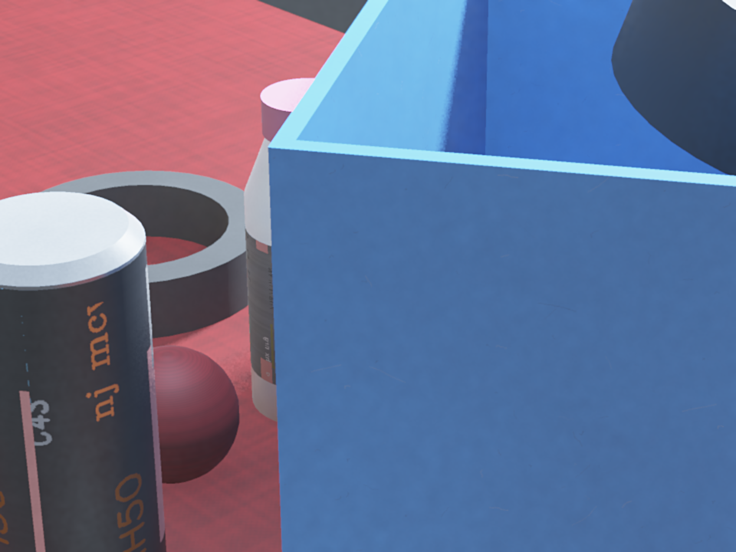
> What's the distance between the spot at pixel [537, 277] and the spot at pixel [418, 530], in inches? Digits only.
3.3
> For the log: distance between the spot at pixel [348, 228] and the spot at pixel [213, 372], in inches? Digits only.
6.7
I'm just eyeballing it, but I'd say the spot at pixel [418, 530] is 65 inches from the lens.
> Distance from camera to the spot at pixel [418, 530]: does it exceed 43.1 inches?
No
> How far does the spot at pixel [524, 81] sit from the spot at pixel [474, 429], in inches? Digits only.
11.7
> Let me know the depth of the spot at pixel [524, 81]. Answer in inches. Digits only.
30.1
